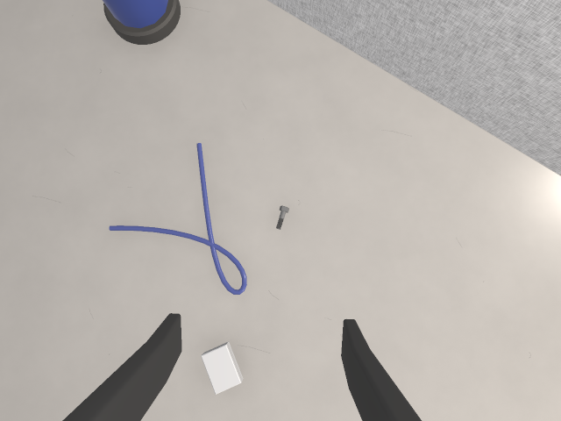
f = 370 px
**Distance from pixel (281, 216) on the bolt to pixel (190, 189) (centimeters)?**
Approximately 11.1 cm.

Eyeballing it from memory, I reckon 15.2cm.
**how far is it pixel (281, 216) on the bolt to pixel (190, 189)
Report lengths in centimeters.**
Approximately 11.1 cm.

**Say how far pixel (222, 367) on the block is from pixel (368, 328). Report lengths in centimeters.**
Approximately 16 cm.

